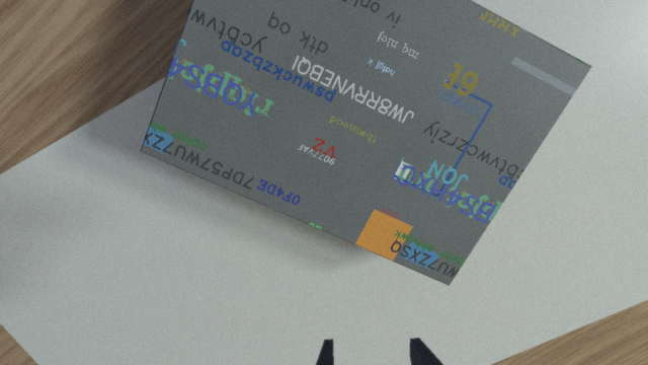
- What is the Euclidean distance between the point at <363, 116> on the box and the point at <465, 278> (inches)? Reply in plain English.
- Taking depth into account, the point at <363, 116> on the box and the point at <465, 278> are 4.8 inches apart.
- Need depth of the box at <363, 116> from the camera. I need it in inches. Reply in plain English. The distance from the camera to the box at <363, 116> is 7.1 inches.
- The box at <363, 116> is at a depth of 7.1 inches.
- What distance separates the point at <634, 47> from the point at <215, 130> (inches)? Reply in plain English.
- The point at <634, 47> and the point at <215, 130> are 8.4 inches apart.
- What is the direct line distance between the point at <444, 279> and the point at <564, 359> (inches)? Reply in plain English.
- The distance from the point at <444, 279> to the point at <564, 359> is 5.6 inches.
